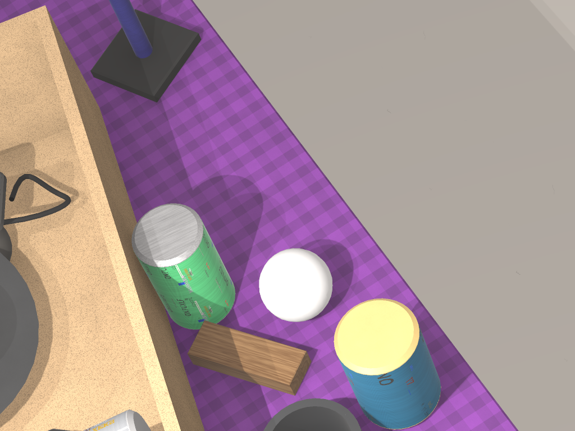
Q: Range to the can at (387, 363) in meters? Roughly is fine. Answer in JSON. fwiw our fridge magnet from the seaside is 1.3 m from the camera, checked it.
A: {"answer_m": 2}
